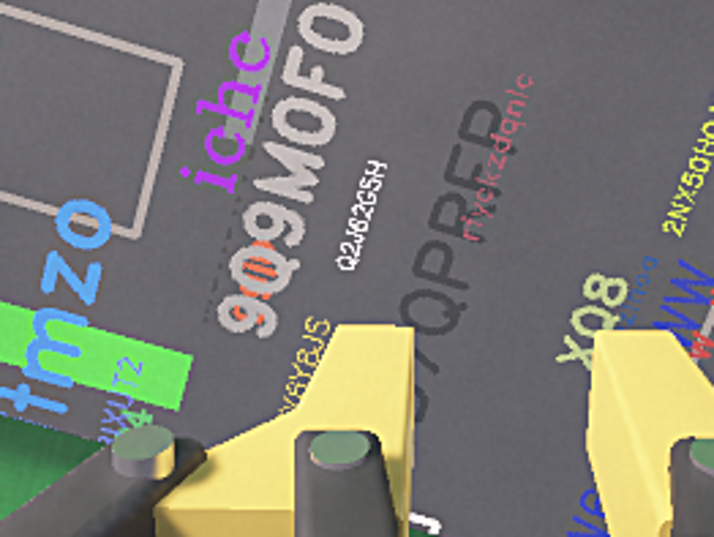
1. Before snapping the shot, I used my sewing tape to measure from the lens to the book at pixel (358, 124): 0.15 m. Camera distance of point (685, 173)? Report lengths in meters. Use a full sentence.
In camera coordinates, point (685, 173) has a depth of 0.149 m.
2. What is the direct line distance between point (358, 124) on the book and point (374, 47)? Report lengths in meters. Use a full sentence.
A straight line from point (358, 124) on the book to point (374, 47) would be 0.013 m long.
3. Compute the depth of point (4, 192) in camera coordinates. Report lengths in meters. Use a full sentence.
Along the camera's viewing axis, point (4, 192) is 0.159 m out.
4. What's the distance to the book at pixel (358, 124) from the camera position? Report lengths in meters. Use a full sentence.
The depth at the book at pixel (358, 124) is 0.15 m.
